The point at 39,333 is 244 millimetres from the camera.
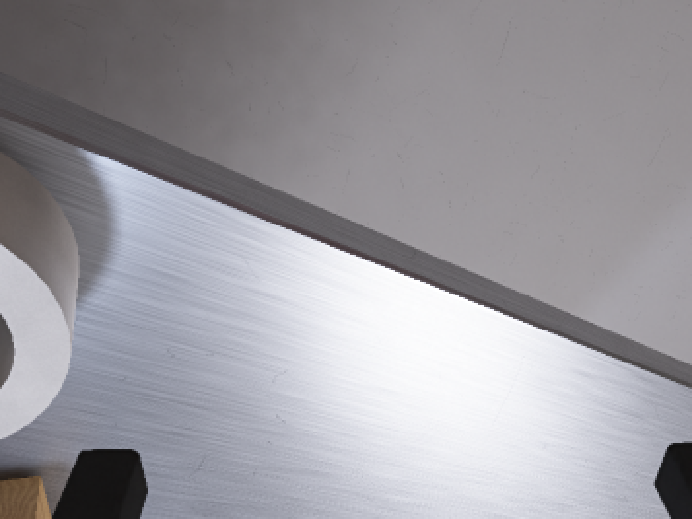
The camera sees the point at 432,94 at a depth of 1044 millimetres.
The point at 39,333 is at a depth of 244 millimetres.
